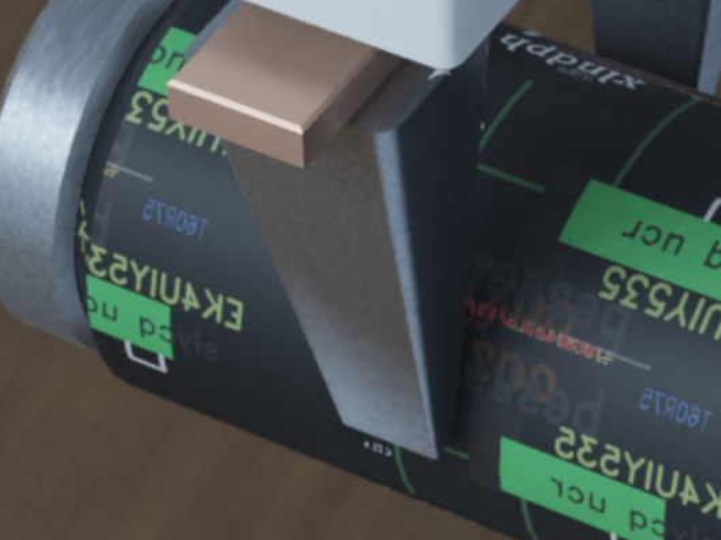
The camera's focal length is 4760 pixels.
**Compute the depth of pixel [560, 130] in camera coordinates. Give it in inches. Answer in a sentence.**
I'd say 23.4 inches.

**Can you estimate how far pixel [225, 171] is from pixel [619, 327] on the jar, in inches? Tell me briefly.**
Roughly 2.2 inches.

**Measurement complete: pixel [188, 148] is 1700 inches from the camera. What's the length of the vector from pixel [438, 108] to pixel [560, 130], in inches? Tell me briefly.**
Roughly 2.3 inches.

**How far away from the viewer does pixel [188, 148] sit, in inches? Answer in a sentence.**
It looks closer to 23.8 inches, so I'd double-check that 1700 inches.

